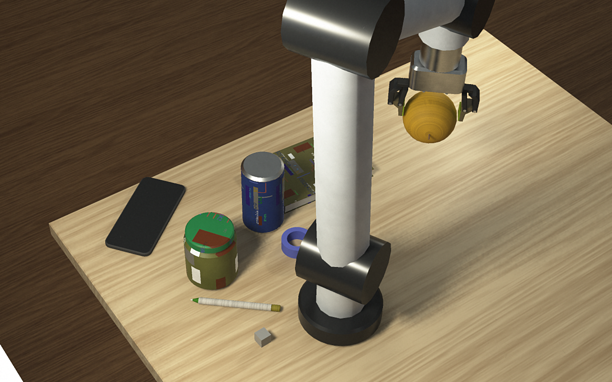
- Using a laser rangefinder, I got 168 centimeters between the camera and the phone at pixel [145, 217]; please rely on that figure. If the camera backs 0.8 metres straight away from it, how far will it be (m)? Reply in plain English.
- Going by the figure you gave, it's 2.48 metres.
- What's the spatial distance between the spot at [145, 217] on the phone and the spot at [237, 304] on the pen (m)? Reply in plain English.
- 0.23 metres
